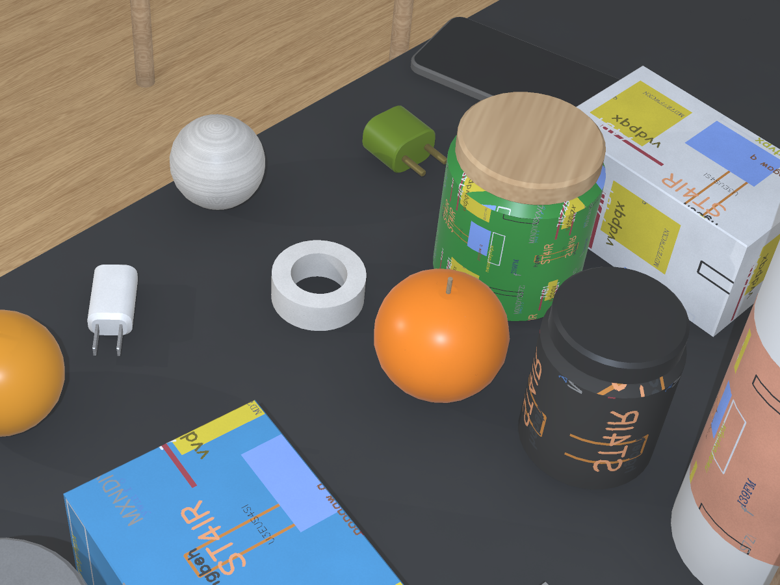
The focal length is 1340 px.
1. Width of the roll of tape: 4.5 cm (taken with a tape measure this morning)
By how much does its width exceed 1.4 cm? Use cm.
It works out to 3.1 cm.
